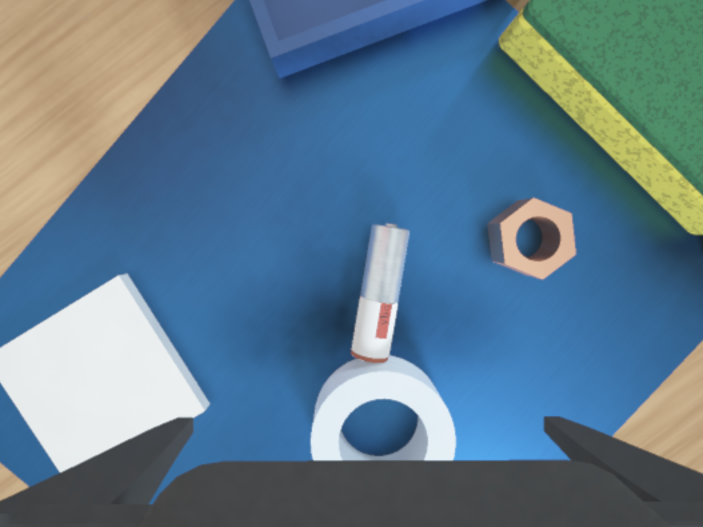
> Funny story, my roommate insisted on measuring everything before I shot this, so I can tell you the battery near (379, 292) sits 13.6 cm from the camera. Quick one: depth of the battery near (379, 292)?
13.6 cm
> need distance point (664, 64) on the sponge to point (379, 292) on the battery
10.8 cm
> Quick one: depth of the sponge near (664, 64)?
12 cm
